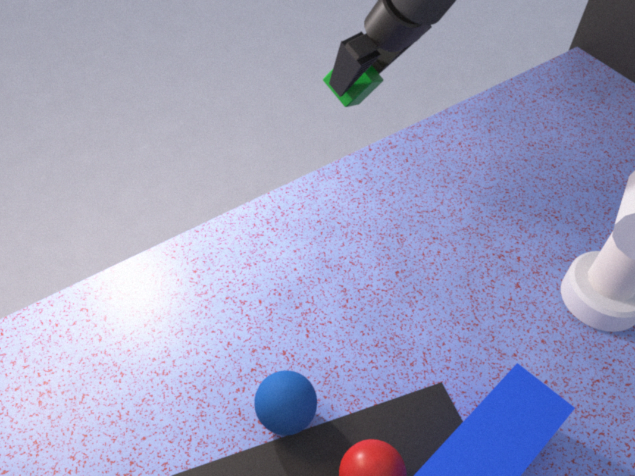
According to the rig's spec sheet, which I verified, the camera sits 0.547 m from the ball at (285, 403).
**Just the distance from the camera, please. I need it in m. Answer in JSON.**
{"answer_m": 0.547}

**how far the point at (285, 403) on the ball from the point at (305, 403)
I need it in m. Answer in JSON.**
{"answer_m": 0.018}

